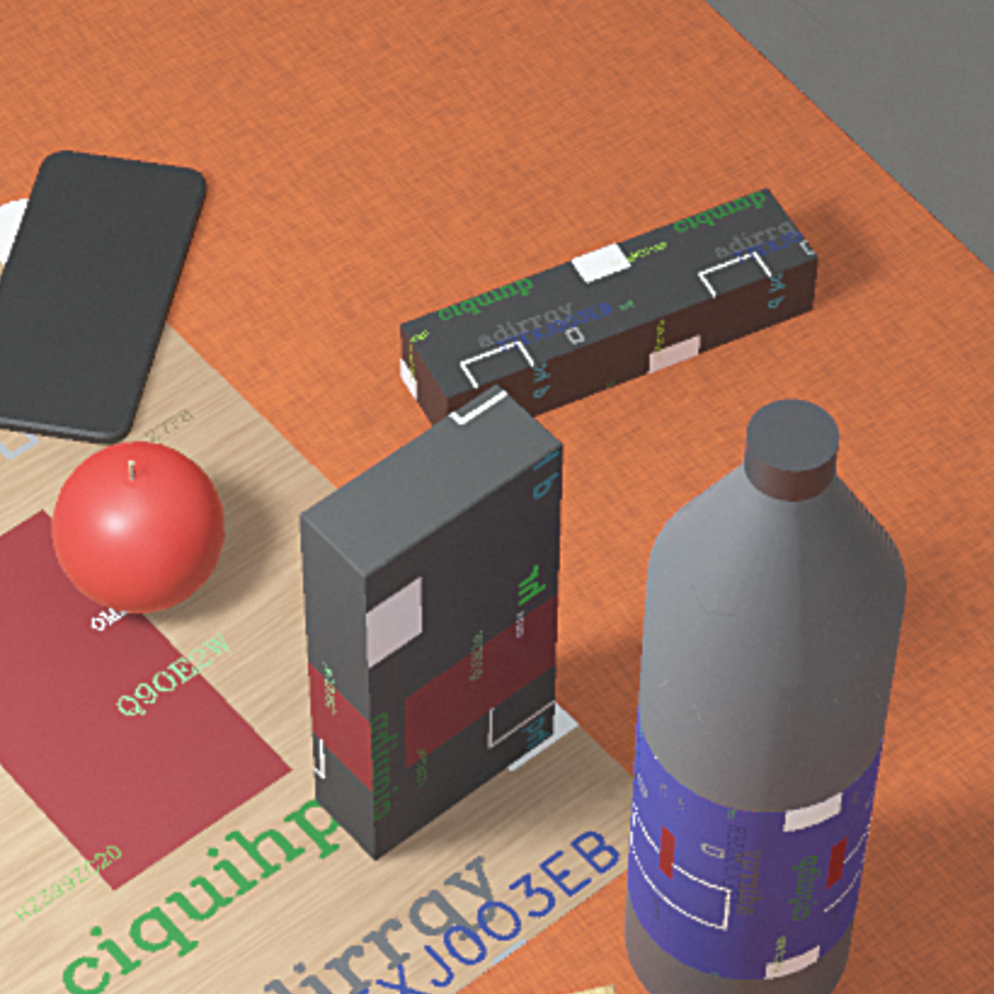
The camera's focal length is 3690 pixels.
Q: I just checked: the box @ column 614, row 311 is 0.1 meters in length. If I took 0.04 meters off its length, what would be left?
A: 0.06 meters
